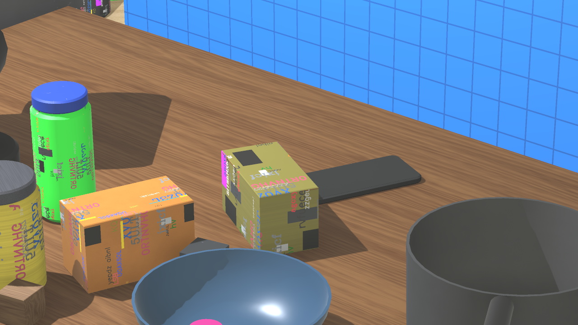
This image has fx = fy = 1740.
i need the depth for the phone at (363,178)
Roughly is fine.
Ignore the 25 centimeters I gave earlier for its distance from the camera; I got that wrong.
Approximately 202 centimeters
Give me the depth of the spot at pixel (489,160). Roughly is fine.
Approximately 208 centimeters
